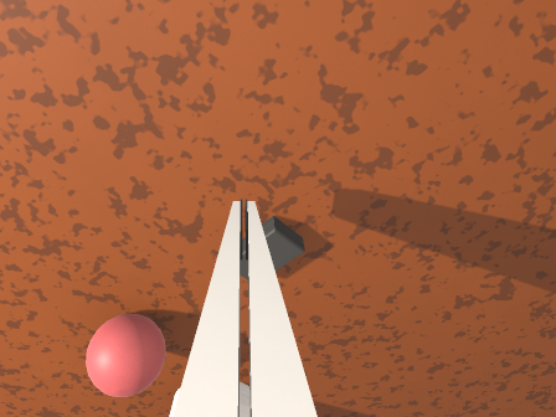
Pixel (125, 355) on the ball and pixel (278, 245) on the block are 98 millimeters apart.
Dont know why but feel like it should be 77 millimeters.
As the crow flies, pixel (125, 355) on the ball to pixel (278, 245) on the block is 98 millimeters.
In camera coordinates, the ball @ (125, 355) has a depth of 209 millimeters.
